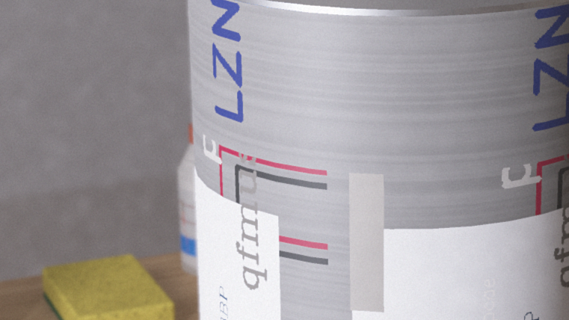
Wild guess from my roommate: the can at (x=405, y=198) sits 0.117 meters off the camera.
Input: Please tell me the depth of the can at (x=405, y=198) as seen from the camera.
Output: 0.268 meters
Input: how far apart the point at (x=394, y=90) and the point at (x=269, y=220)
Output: 0.032 meters
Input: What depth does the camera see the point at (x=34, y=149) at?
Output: 2.571 meters
